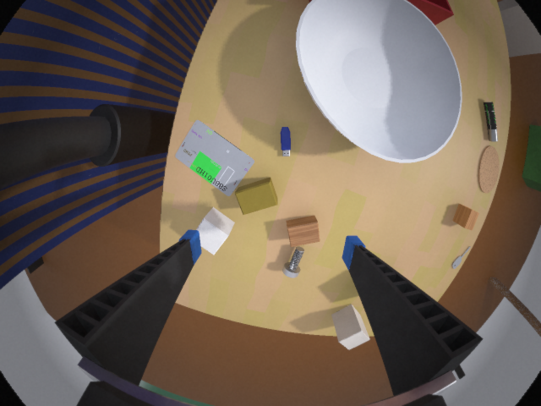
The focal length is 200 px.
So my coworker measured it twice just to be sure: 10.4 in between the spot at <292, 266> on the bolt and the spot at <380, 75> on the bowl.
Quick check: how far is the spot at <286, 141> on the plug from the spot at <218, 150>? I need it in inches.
Approx. 3 in
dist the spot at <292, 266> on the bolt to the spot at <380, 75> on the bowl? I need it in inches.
10.4 in
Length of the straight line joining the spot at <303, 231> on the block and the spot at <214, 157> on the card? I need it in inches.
Approx. 5.2 in
